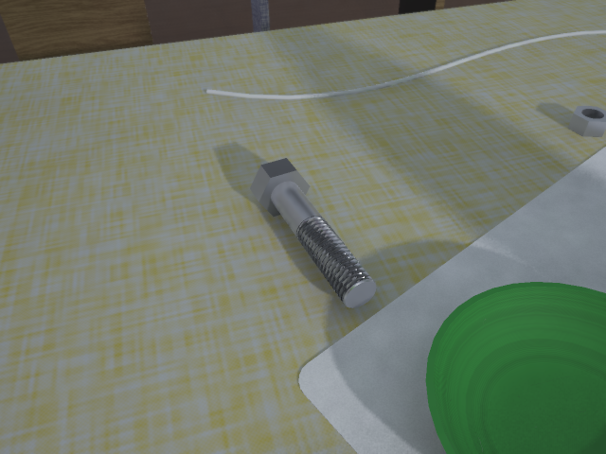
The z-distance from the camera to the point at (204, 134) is 40 centimeters.
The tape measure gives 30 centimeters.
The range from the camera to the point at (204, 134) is 30 centimeters.
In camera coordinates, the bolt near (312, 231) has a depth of 20.5 centimeters.
